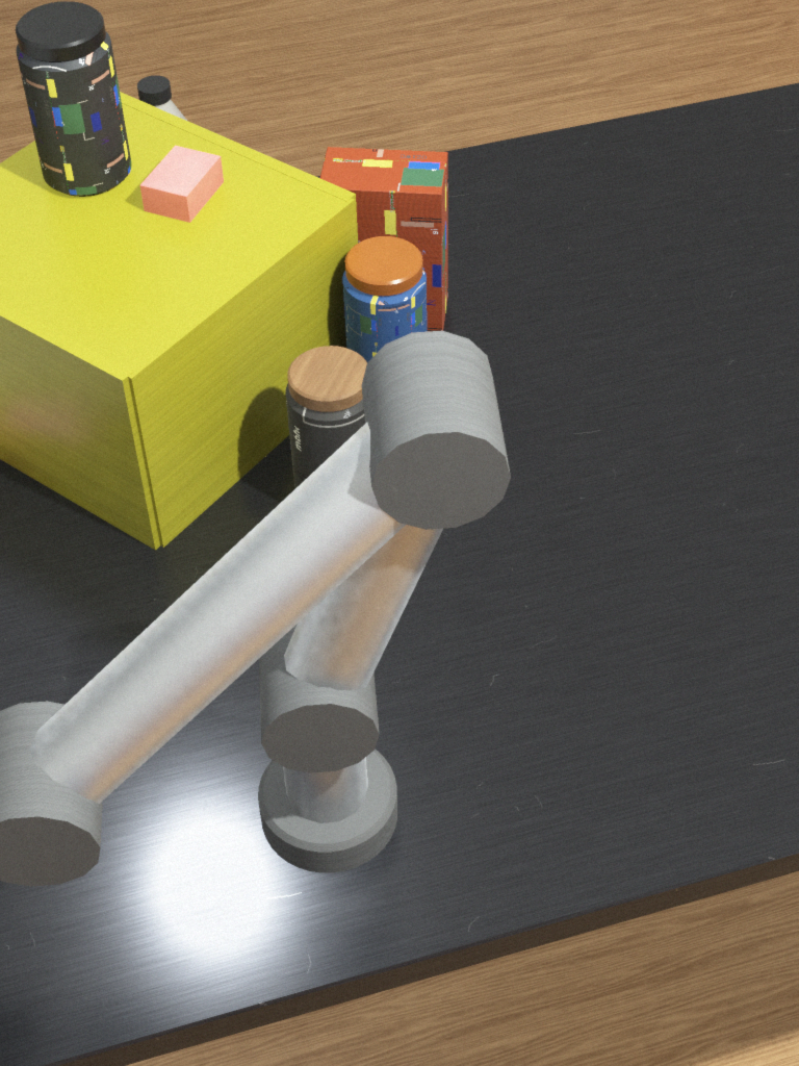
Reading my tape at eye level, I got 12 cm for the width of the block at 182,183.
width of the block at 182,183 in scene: 12 cm
